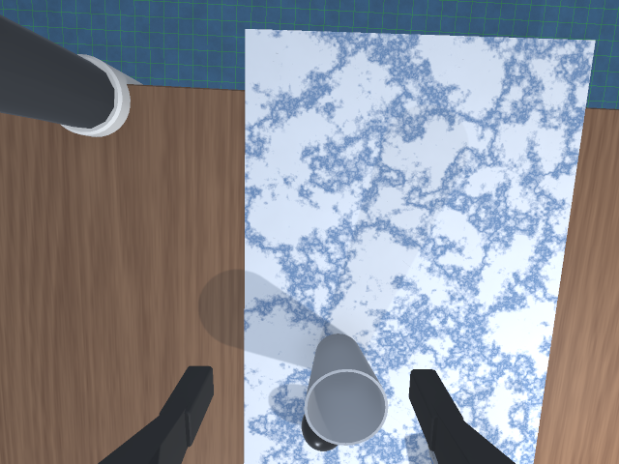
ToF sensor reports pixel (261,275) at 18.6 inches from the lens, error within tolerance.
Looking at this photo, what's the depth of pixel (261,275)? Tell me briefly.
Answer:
Pixel (261,275) sits 18.6 inches from the camera.
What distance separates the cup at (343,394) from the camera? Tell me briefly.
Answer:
The cup at (343,394) sits 17.8 inches from the camera.
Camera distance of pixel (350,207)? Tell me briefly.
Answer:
The range from the camera to pixel (350,207) is 18 inches.
